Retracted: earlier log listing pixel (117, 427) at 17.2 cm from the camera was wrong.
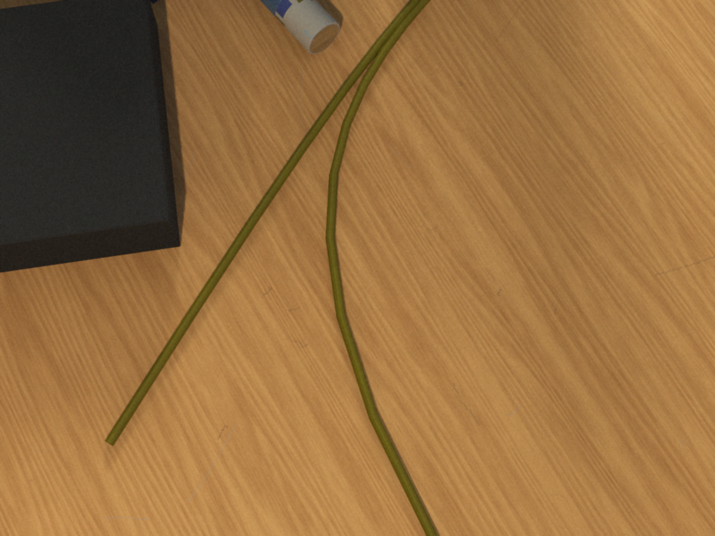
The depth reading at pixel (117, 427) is 50.2 cm.
